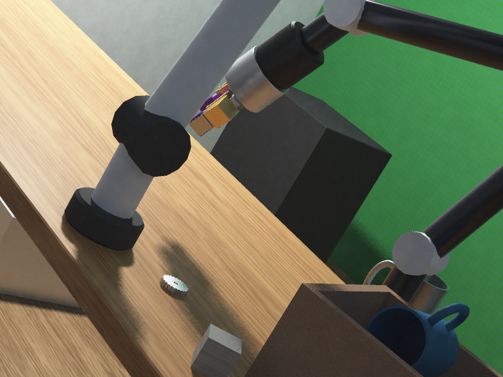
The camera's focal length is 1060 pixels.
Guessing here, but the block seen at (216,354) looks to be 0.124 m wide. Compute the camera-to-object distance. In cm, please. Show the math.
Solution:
Physical size ~ 4.2 cm
Edges: (198, 344), (235, 363)
Apparent size = sqrt((235 - 198)**2 + (363 - 344)**2) = 42 px
Depth = focal length * physical size / apparent size = 1060 * 4.2 / 42 = 106.0 cm
